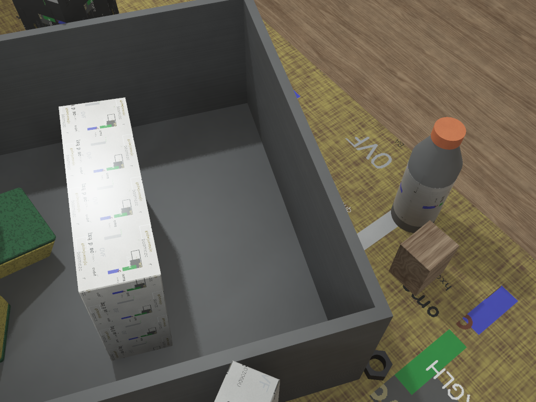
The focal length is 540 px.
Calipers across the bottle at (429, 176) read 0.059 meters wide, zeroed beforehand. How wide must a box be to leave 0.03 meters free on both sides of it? 0.119 meters
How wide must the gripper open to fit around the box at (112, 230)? 0.072 meters
